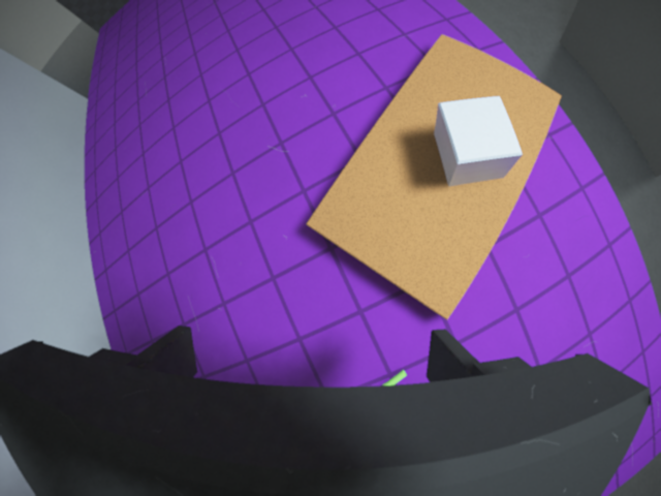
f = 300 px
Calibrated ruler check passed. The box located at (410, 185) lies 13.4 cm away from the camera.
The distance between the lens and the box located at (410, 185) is 13.4 cm.
